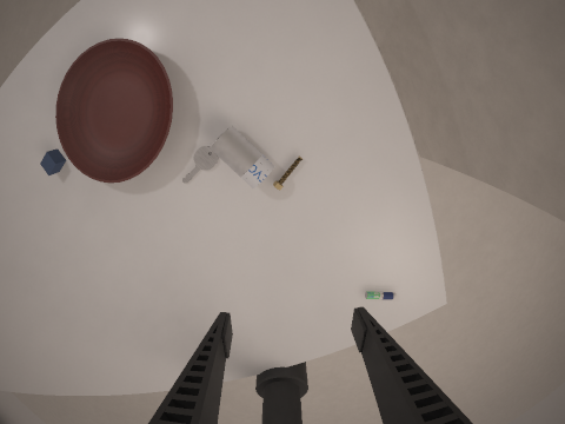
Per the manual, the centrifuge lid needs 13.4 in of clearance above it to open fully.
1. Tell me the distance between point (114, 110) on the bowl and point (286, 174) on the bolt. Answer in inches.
8.5 in
